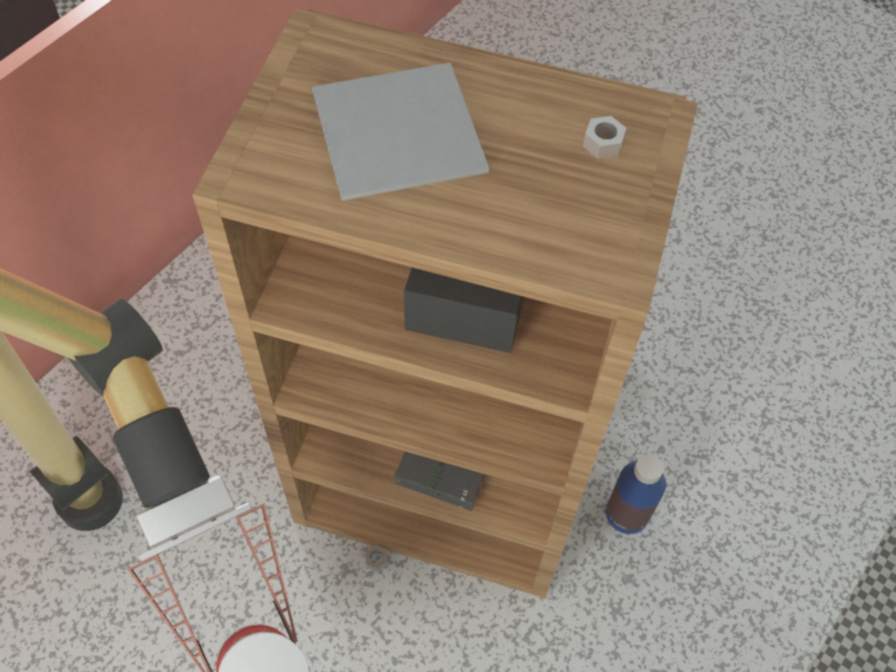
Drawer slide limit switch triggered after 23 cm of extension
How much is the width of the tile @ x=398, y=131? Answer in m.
0.104
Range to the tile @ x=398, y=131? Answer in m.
0.715
